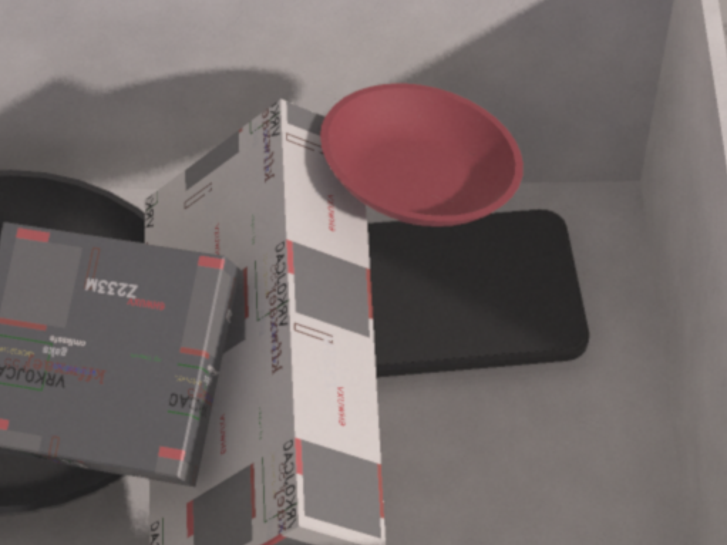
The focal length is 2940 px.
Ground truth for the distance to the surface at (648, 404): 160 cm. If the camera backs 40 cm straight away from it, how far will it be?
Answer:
200 cm
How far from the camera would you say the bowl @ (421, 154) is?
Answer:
150 cm
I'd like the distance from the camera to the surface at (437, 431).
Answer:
158 cm
